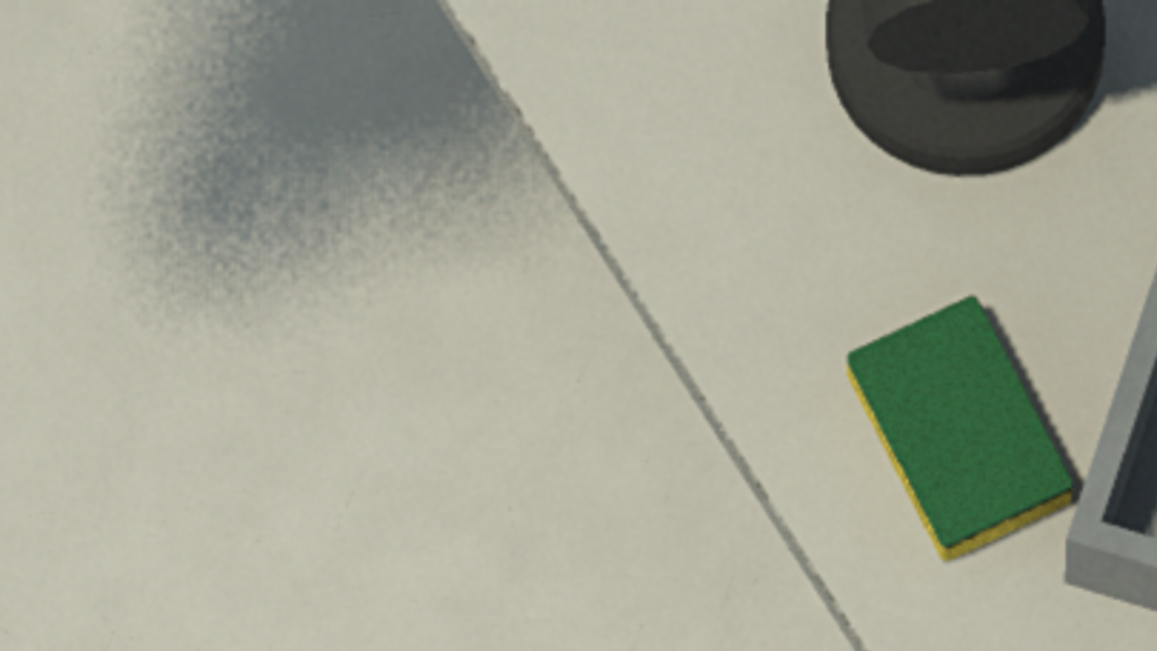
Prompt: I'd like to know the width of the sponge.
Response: 0.08 m

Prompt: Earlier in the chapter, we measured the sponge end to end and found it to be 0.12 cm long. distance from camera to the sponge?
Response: 3.69 m

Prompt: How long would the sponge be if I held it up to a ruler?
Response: It looks closer to 0.12 m, so I'd double-check that 0.12 cm.

